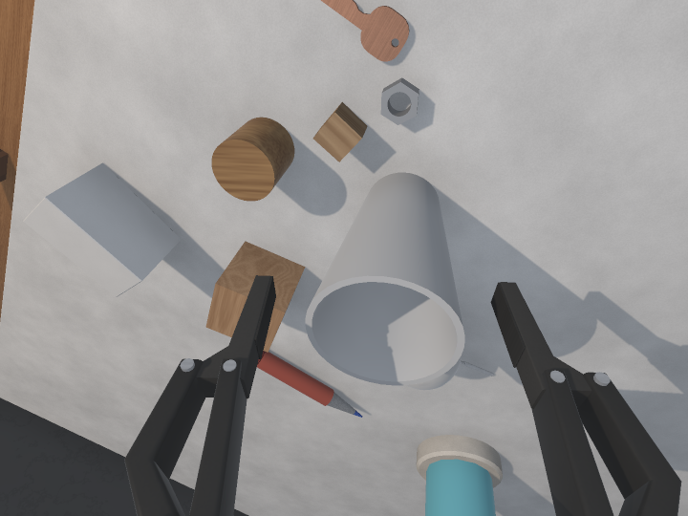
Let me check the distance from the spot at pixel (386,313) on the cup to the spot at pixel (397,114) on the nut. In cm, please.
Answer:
The straight-line distance between the spot at pixel (386,313) on the cup and the spot at pixel (397,114) on the nut is 11 cm.
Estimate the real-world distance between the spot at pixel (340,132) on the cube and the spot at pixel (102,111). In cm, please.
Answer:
Measured point to point, the spot at pixel (340,132) on the cube and the spot at pixel (102,111) are 16.6 cm apart.
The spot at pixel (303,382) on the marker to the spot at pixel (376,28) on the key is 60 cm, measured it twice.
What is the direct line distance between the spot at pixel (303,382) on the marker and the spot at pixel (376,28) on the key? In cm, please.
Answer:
The spot at pixel (303,382) on the marker and the spot at pixel (376,28) on the key are 60 cm apart.
